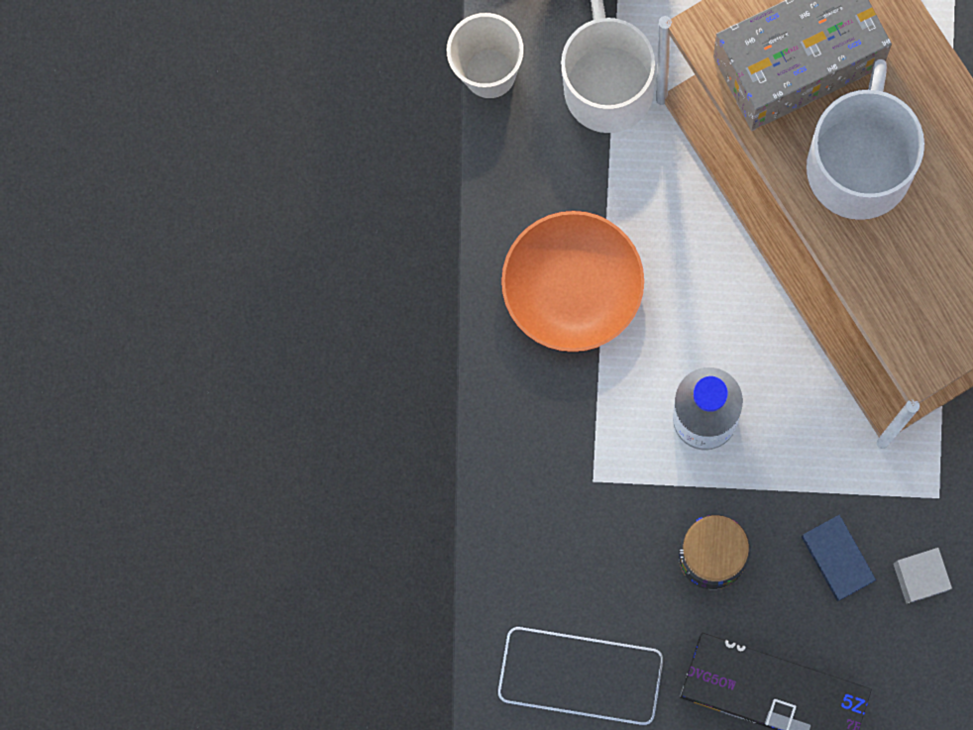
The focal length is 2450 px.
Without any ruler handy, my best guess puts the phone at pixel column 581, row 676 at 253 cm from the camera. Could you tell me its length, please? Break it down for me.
Distance ≈ 227.4 cm
Edge pixels: (503, 663), (658, 688)
Span in the image = √((658 - 503)² + (688 - 663)²) = 157 px
Actual span = distance × span in the image / focal length = 227.4 × 157 / 2450 = 14.6 cm
